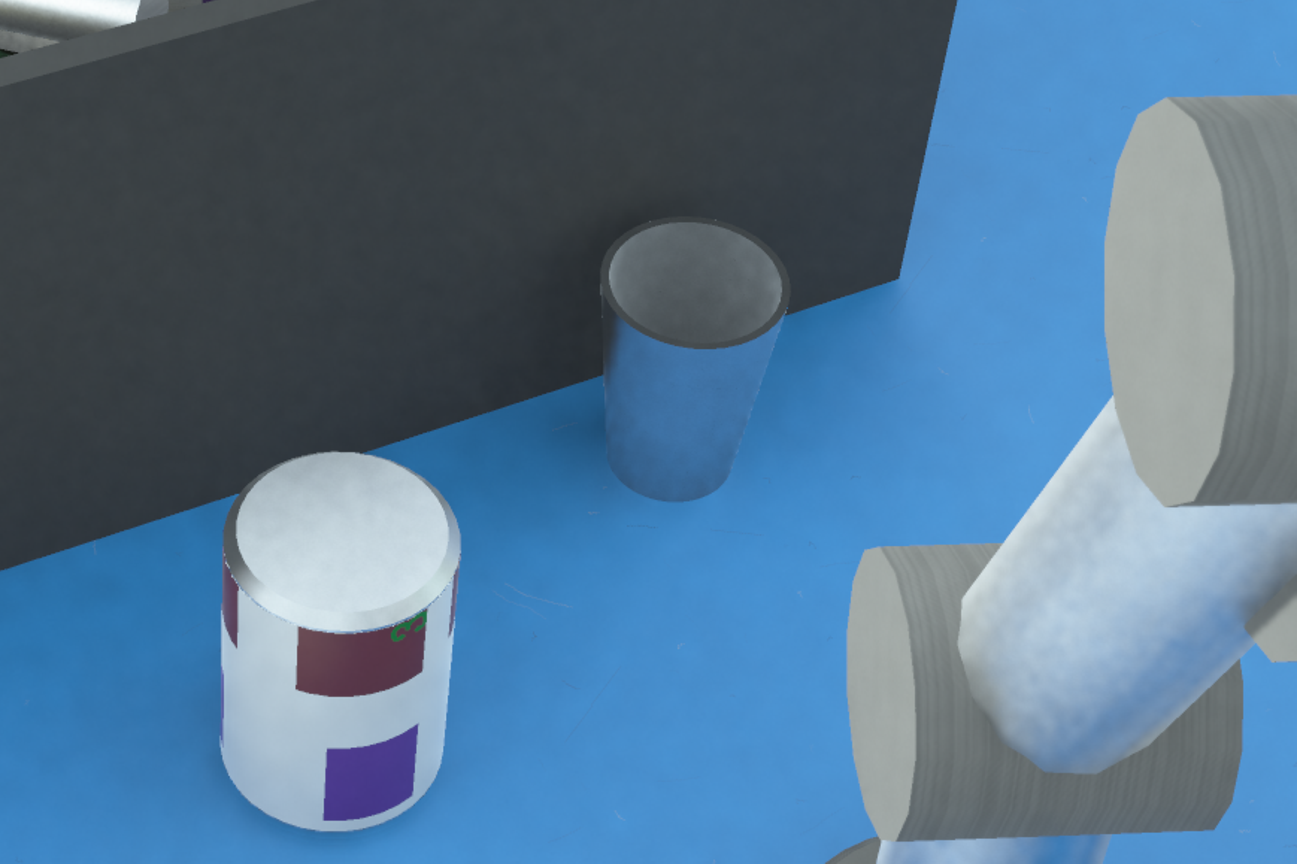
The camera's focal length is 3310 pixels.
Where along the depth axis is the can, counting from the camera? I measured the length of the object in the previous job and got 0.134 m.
roughly 1.005 m
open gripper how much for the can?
roughly 0.072 m
